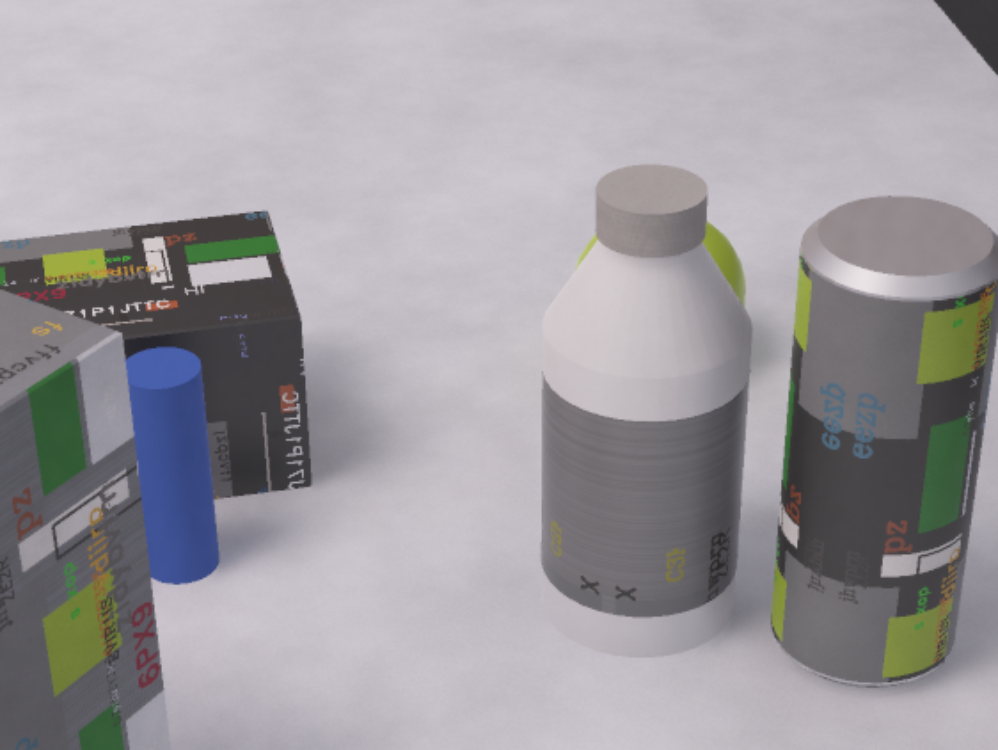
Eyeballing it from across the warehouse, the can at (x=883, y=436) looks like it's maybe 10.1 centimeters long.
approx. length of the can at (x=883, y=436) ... 13.9 centimeters
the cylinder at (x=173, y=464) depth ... 66.3 centimeters
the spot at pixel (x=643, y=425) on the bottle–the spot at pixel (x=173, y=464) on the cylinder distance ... 14.7 centimeters
